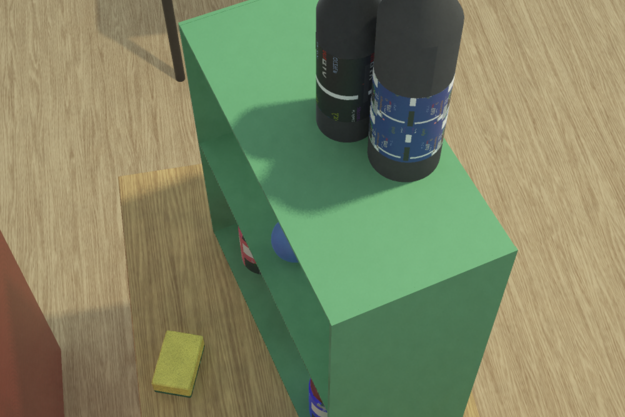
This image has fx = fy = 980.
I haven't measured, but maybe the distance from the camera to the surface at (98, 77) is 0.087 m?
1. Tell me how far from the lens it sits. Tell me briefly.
Depth: 2.818 m.
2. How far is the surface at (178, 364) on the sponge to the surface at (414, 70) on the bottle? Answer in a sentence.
It's about 0.759 m.
